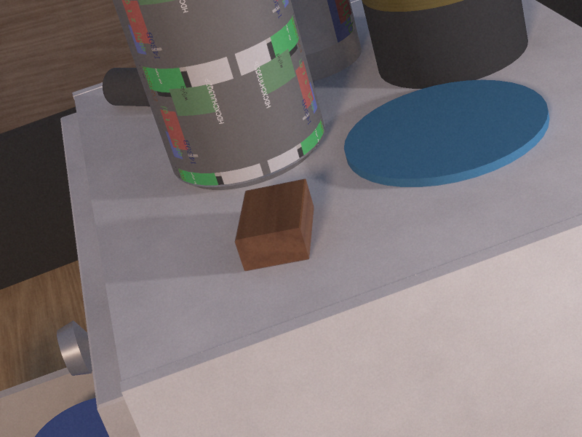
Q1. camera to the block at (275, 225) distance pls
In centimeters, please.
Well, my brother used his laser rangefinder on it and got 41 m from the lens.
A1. Roughly 41.3cm. The 41 m figure must have the wrong number or unit.

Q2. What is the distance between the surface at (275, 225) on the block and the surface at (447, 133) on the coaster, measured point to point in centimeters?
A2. That's roughly 9.8cm.

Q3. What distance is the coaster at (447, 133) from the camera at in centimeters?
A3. Looks like 46.5cm.

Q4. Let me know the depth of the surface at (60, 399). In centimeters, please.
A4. Maybe 71.2cm.

